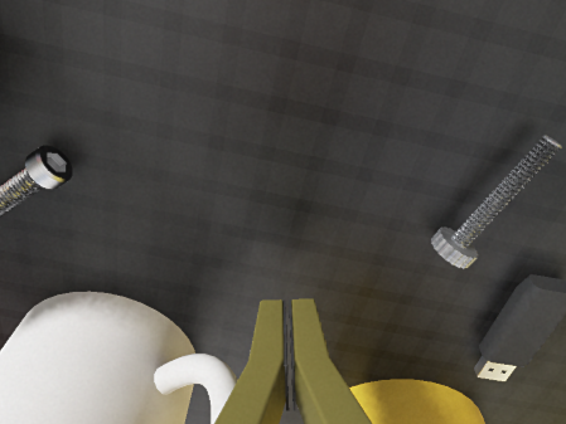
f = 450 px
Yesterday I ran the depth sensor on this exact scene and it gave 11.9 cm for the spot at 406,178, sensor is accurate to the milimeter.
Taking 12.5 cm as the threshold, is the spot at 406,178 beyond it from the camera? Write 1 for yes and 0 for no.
0
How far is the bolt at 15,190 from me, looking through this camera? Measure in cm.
Depth: 11.6 cm.
